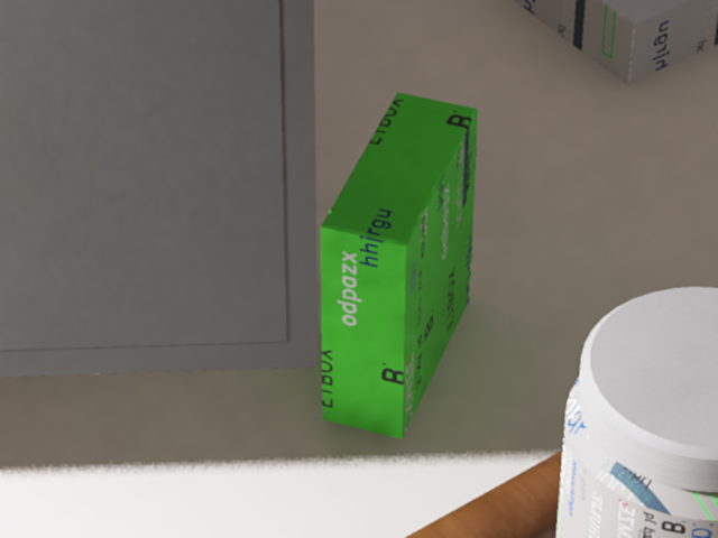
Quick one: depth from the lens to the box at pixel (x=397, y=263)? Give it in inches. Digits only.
30.1
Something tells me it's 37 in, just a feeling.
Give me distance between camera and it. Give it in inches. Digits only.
30.1
